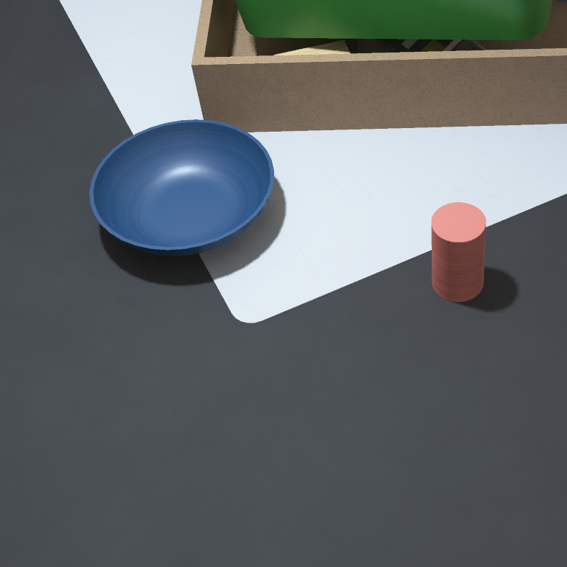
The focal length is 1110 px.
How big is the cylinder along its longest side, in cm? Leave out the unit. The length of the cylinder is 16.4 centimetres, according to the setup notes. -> 16.4
